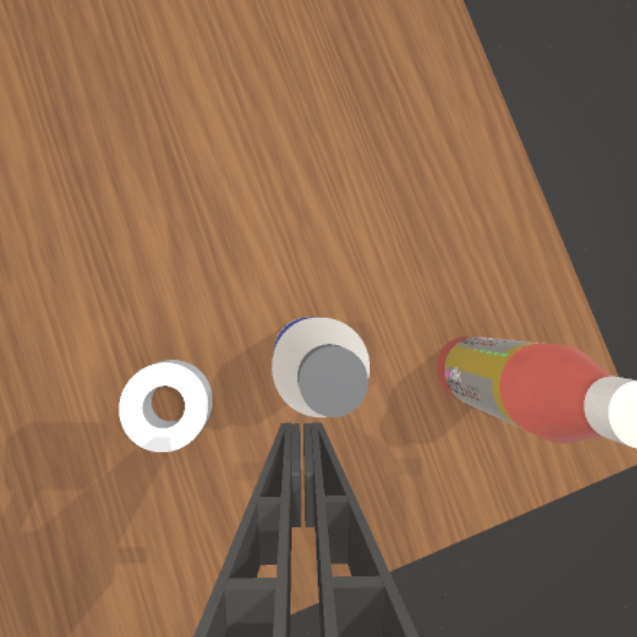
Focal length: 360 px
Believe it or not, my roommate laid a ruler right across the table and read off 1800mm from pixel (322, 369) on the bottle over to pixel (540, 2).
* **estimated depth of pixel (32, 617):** 285mm
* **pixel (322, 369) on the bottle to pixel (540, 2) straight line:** 1800mm
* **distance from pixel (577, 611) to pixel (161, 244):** 1672mm
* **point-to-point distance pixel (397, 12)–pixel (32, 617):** 593mm
